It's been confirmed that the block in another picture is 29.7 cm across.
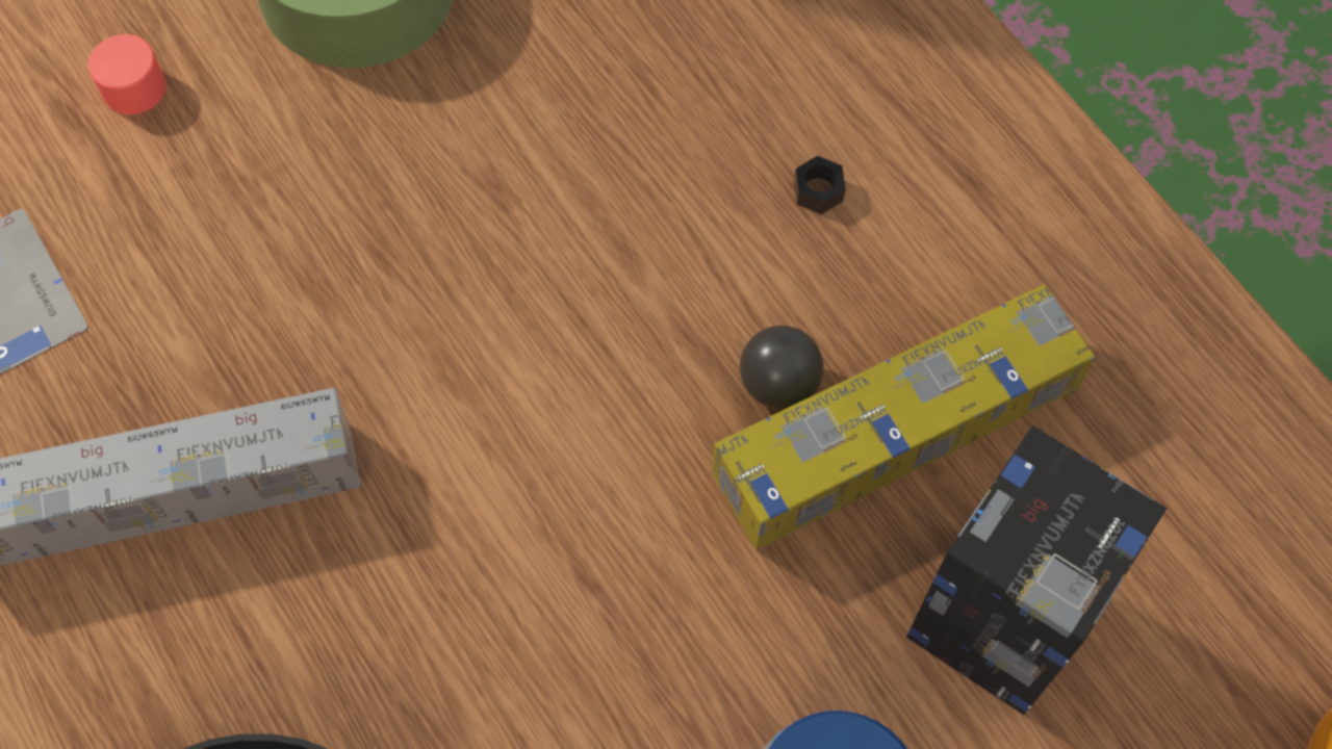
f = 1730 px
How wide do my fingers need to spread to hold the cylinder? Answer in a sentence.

Edge to edge, the cylinder spans 3.5 cm.

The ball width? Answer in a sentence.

For the ball, the width is 4.2 cm.

